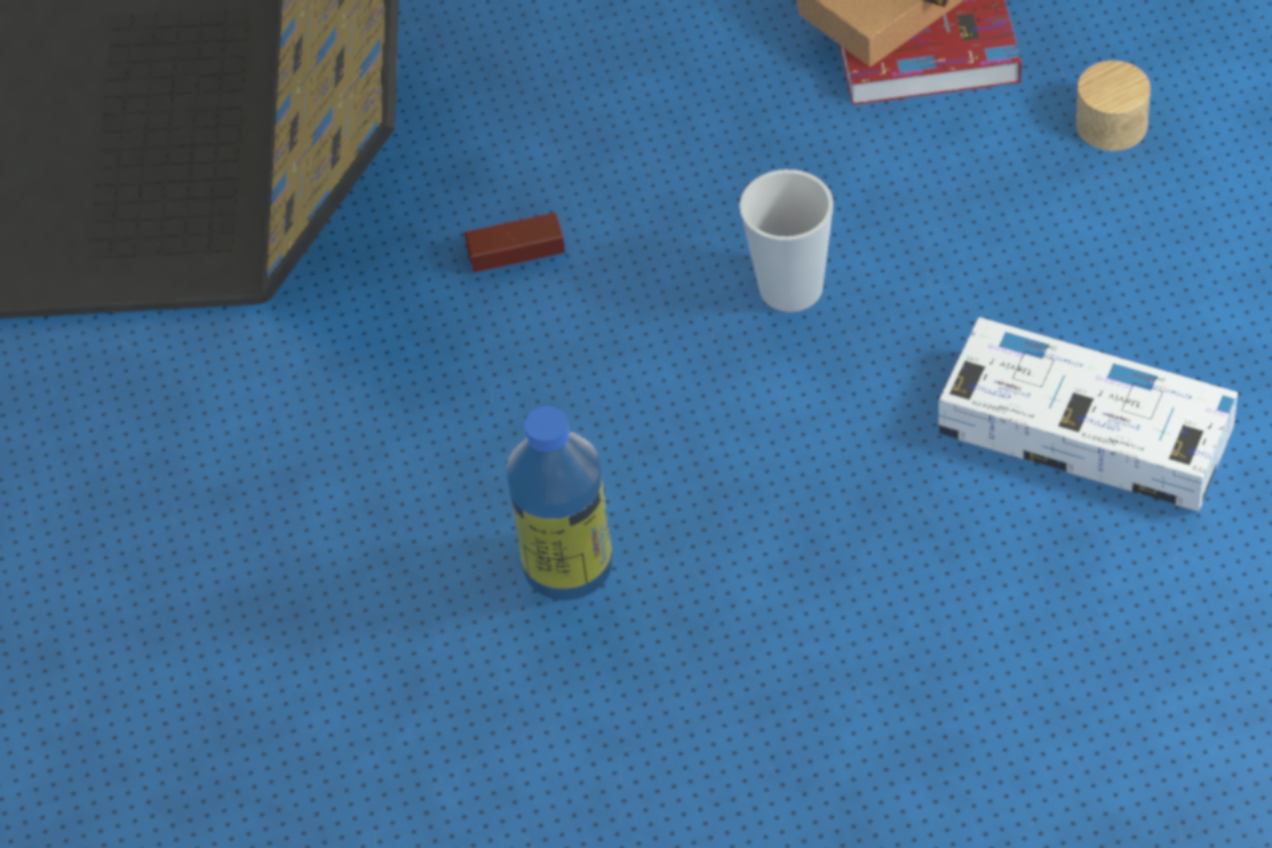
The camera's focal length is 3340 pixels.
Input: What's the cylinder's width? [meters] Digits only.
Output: 0.06
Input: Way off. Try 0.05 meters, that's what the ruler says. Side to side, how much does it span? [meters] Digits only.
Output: 0.05
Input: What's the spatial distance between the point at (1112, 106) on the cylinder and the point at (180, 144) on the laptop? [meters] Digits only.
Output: 0.66
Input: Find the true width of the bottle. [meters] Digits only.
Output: 0.06
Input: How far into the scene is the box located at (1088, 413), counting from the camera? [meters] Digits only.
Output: 2.2
